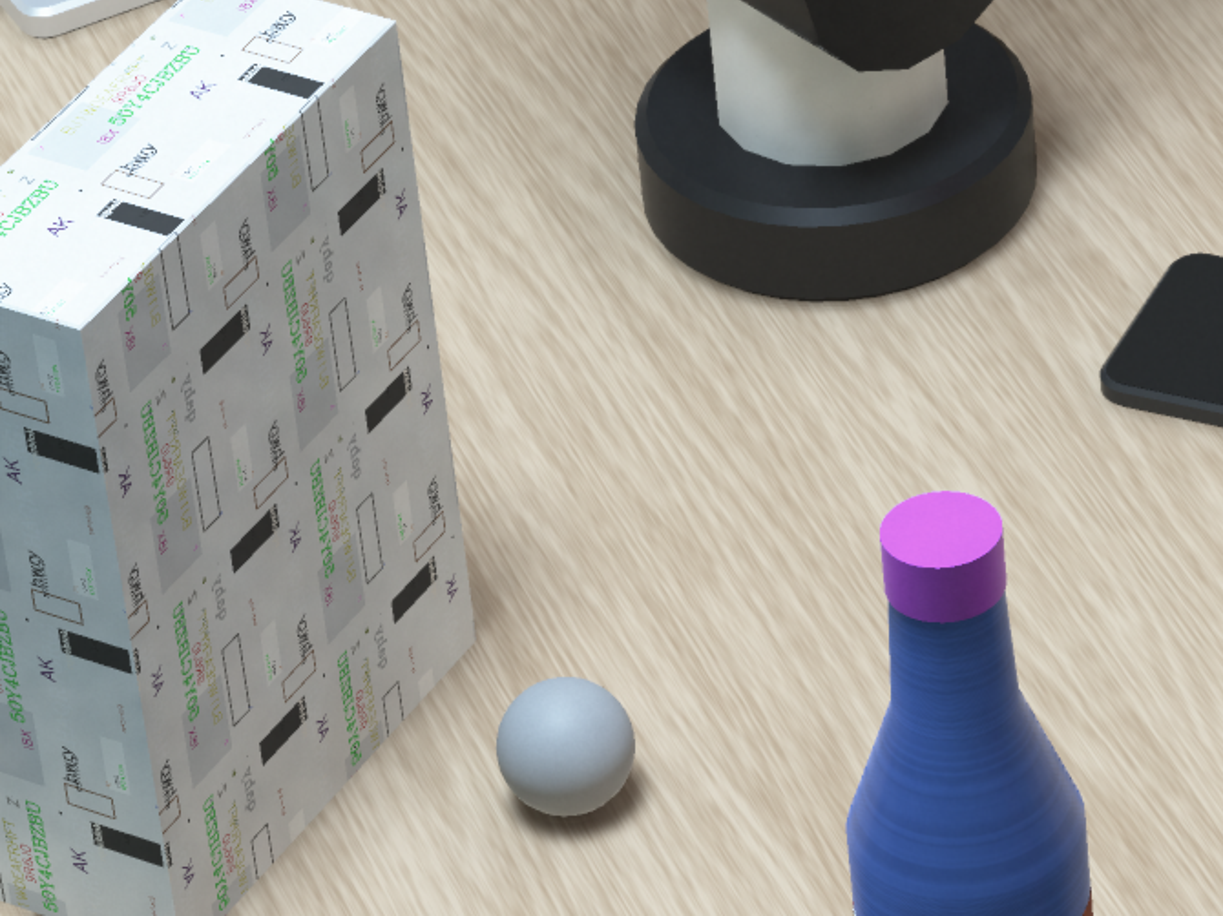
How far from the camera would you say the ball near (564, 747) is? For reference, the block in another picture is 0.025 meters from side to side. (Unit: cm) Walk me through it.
Actual size ~ 3.8 cm
Edge pixels: (497, 746), (634, 746)
Size in the image = 634 - 497 = 137 px
Focal length ~ 7800 px
Distance from the camera = focal length * actual size / size in the image = 7800 * 3.8 / 137 = 216.4 cm
